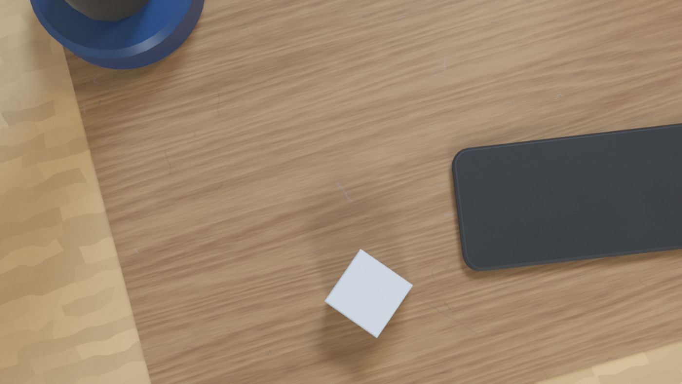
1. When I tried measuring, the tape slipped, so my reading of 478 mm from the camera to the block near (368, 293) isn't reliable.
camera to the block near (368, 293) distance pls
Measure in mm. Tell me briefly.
About 522 mm from the camera.
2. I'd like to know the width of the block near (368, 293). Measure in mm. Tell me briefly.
34 mm or so.
